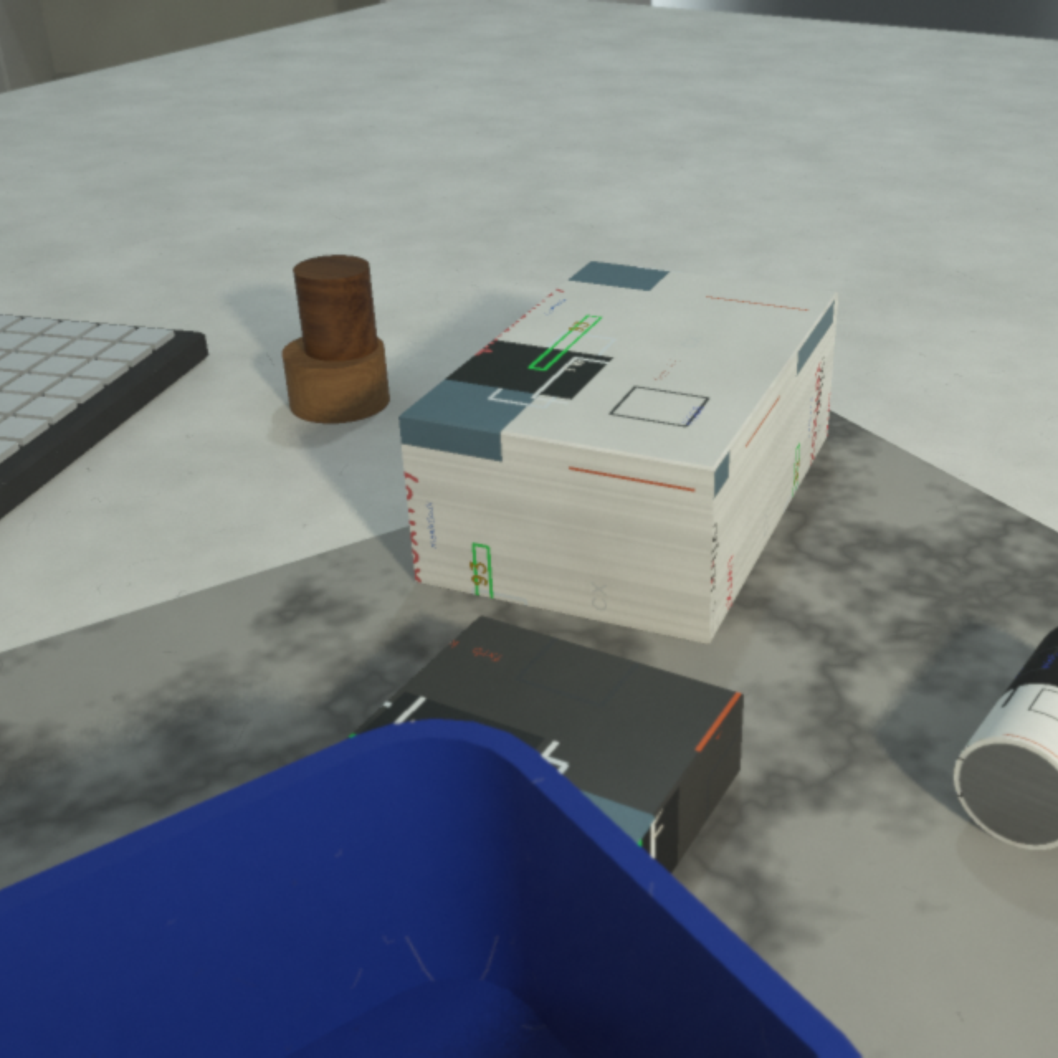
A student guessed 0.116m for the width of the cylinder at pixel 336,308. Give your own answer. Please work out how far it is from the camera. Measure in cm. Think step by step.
Physical size ≈ 2.9 cm
Edges: (299, 312), (373, 303)
Size in pixels = √((373 - 299)² + (312 - 303)²) = 75 px
Focal length ≈ 1310 px
Depth = focal length · physical size / size in pixels = 1310 · 2.9 / 75 = 50.7 cm
